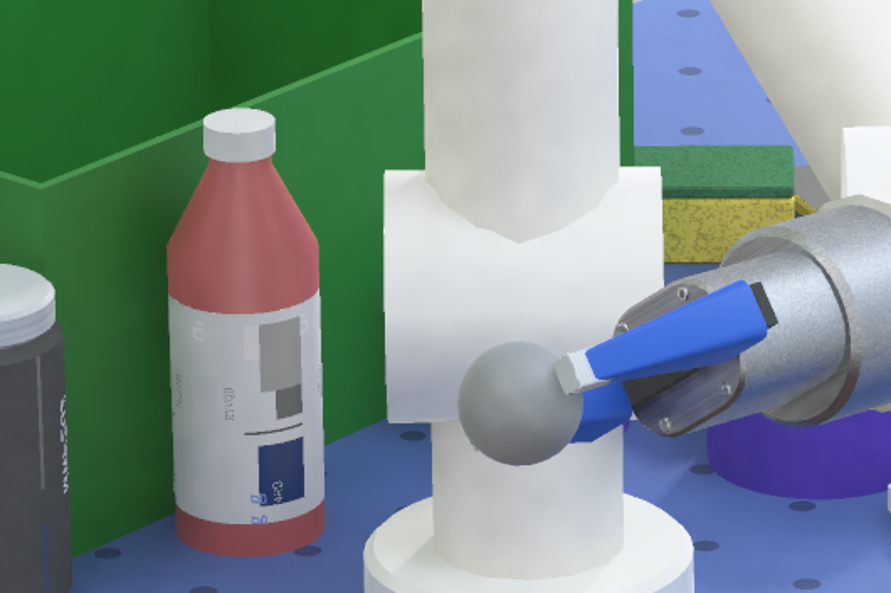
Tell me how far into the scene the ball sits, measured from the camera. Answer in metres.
2.9

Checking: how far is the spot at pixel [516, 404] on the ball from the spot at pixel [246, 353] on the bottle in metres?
0.7

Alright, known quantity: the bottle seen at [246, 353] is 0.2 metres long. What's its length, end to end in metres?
0.2

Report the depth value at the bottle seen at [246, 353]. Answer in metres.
3.7

